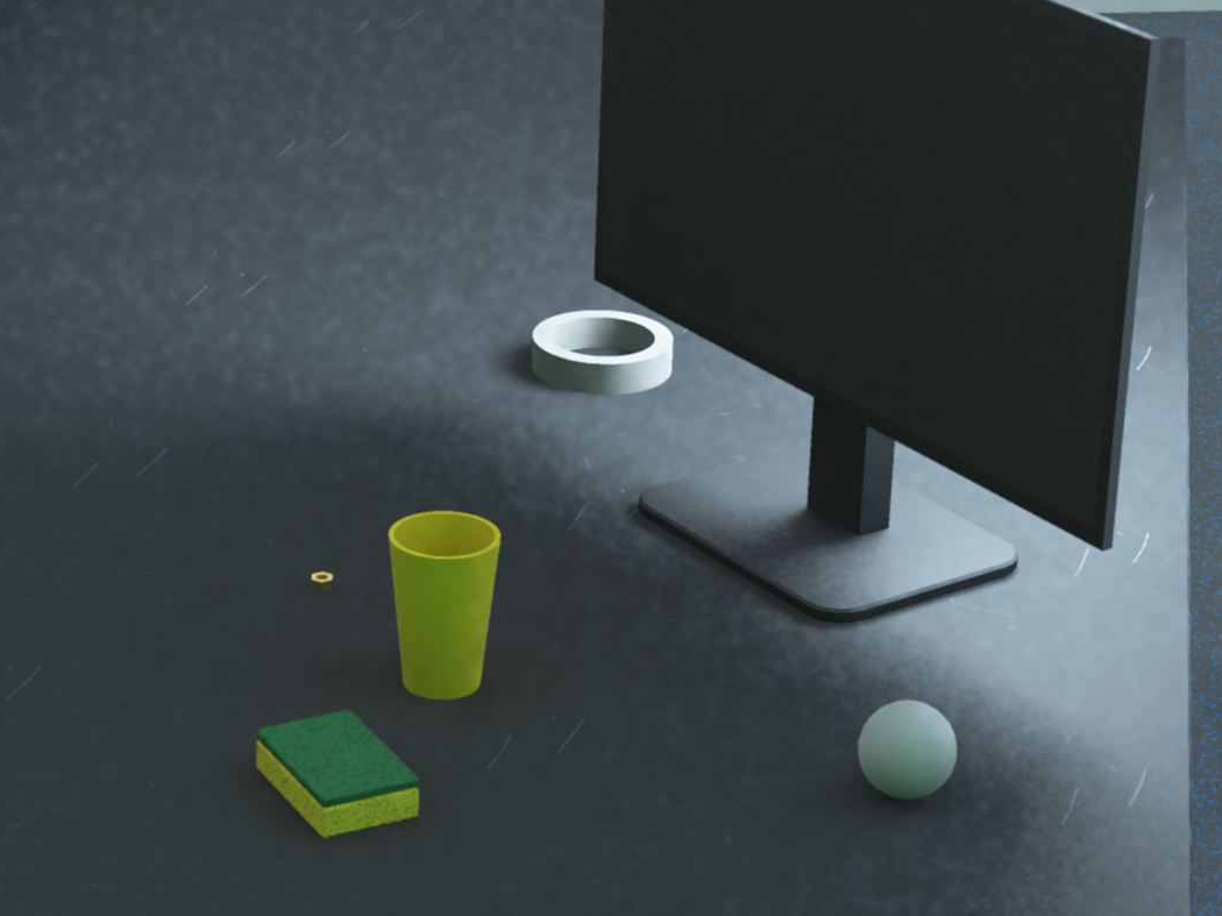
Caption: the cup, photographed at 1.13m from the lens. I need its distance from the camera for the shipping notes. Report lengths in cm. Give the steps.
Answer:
Depth ~ 113.0 cm (your figure)
There's nothing to calculate: the depth is 113.0 cm.
